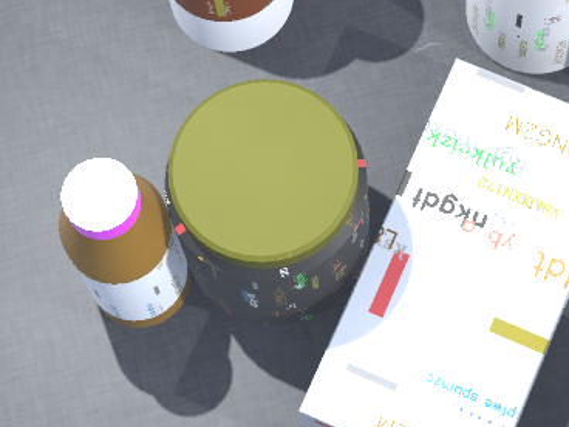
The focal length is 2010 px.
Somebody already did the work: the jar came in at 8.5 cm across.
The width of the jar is 8.5 cm.
